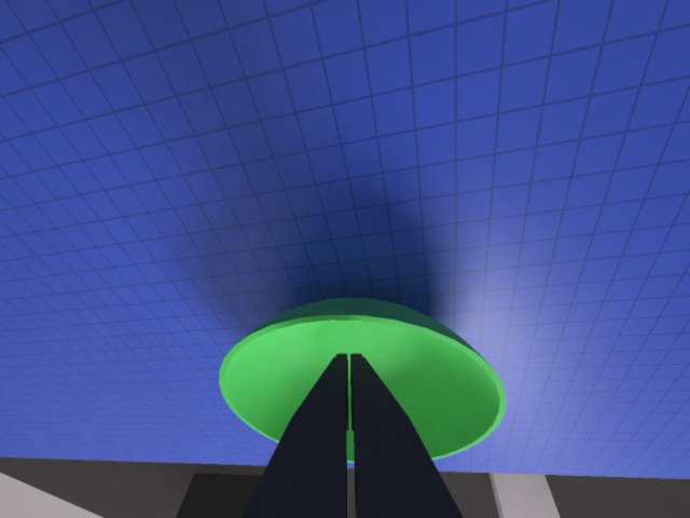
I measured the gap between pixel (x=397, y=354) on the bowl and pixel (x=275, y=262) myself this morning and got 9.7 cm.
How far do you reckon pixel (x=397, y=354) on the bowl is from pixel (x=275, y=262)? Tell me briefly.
Measured point to point, pixel (x=397, y=354) on the bowl and pixel (x=275, y=262) are 9.7 cm apart.

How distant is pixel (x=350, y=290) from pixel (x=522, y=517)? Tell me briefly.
The direct distance between pixel (x=522, y=517) and pixel (x=350, y=290) works out to 215.8 cm.

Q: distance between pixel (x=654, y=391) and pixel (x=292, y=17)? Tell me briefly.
The vector from pixel (x=654, y=391) to pixel (x=292, y=17) has a length of 29 cm.

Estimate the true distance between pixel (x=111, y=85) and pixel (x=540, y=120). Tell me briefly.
The direct distance between pixel (x=111, y=85) and pixel (x=540, y=120) works out to 16.1 cm.

